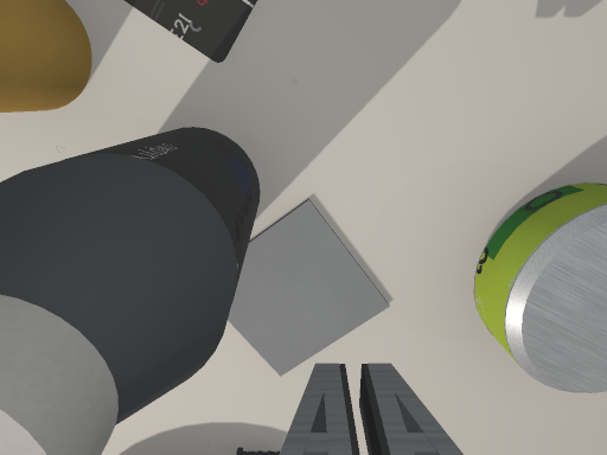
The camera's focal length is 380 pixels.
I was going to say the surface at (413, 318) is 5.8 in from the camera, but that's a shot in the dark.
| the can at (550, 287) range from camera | 5.6 in |
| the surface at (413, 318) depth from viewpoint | 7.2 in |
